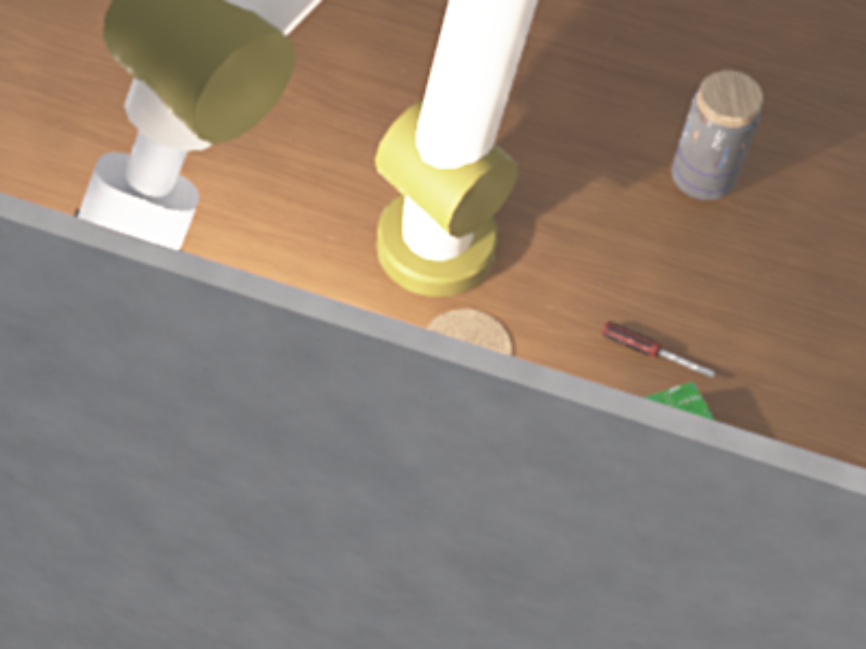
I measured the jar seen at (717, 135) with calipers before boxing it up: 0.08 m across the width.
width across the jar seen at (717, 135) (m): 0.08
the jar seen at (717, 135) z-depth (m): 2.22
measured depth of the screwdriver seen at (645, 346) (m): 2.21
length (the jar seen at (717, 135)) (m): 0.17
